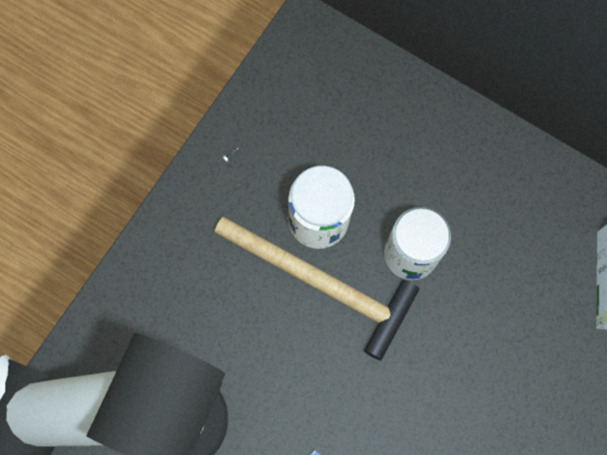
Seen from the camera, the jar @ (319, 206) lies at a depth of 1.2 m.
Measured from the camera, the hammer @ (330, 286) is 1.3 m away.
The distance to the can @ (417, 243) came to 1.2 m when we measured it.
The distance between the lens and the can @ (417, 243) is 1.2 m.
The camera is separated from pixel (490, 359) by 1.3 m.
